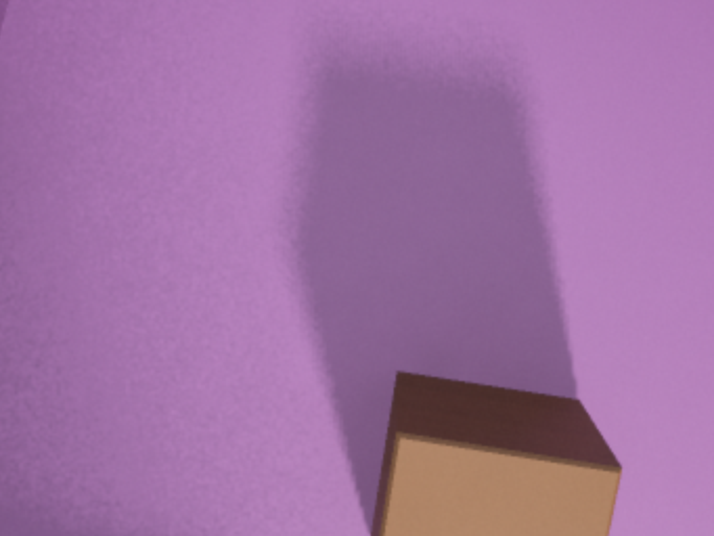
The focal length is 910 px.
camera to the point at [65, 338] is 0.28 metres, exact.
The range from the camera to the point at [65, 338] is 0.28 metres.
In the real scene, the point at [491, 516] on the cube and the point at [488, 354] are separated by 0.061 metres, point to point.
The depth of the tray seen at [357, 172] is 0.267 metres.
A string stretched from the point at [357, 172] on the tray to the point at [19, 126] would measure 0.102 metres.
